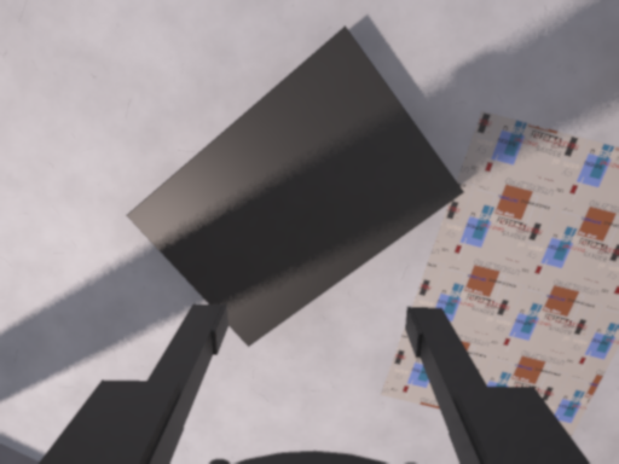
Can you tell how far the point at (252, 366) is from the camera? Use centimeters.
Its depth is about 44 cm.
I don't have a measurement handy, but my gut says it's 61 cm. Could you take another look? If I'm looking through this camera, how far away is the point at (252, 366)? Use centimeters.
Around 44 cm.
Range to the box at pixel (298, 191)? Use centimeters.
About 35 cm from the camera.
